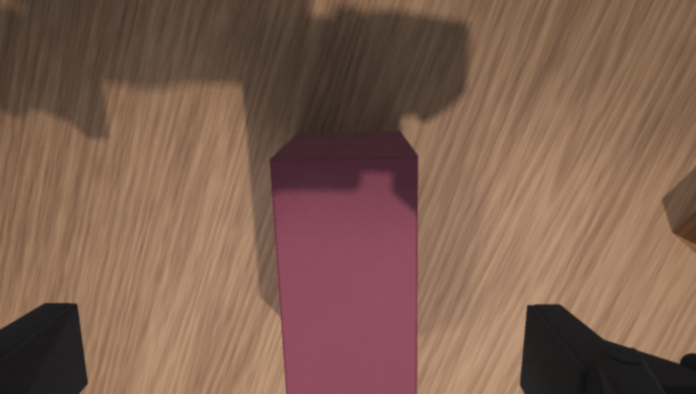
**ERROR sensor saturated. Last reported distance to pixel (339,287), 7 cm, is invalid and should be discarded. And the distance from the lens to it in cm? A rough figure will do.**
14 cm

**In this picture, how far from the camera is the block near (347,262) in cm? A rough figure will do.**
14 cm

